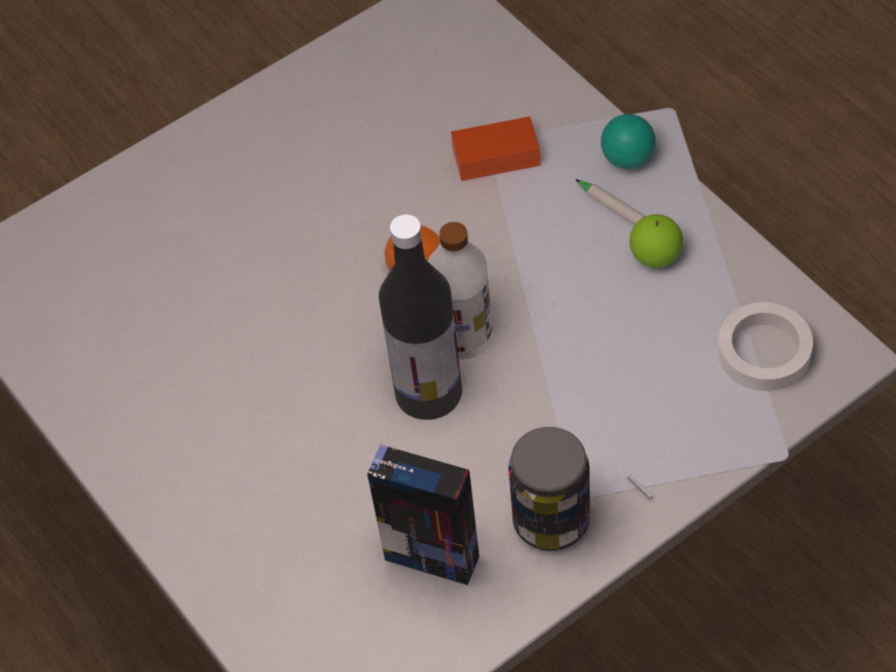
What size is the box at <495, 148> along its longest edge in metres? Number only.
0.1

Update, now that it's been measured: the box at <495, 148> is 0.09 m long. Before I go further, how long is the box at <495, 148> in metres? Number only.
0.09

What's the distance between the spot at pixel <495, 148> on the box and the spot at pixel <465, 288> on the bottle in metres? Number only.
0.27

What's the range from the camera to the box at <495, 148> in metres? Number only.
1.98

